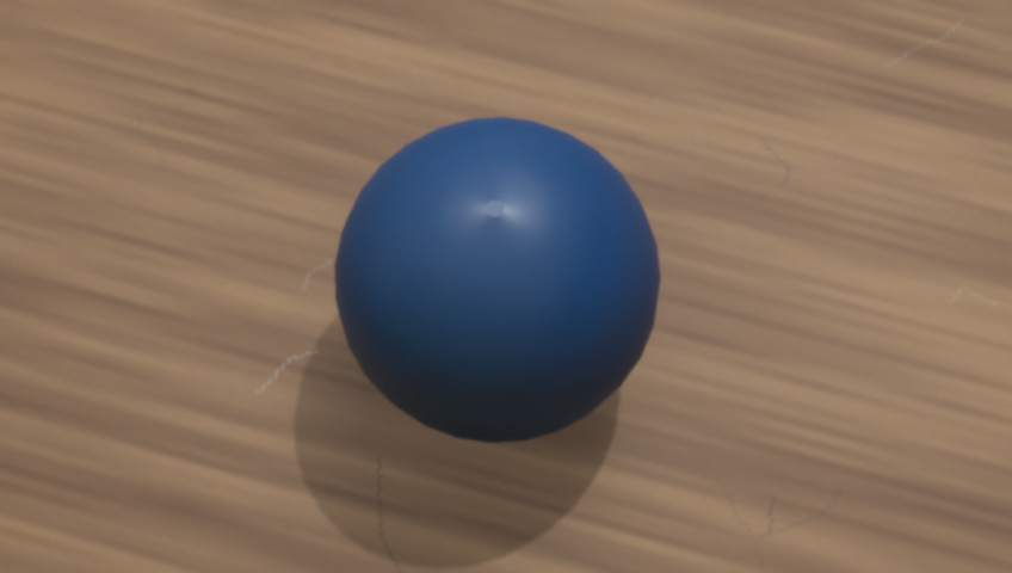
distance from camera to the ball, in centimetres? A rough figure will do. 32 cm
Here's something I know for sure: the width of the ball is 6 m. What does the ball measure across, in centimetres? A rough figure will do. It looks closer to 6 cm, so I'd double-check that 6 m.
